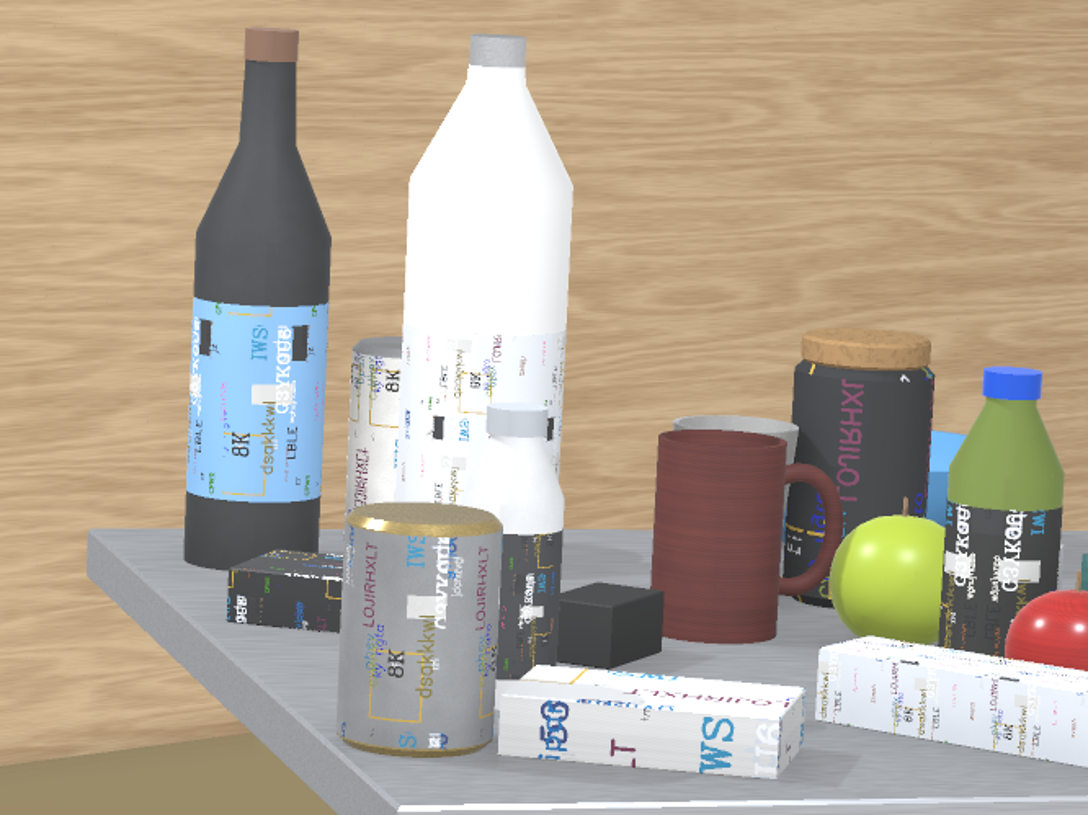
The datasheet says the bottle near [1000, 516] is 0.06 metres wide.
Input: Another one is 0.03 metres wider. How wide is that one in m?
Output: 0.09 metres
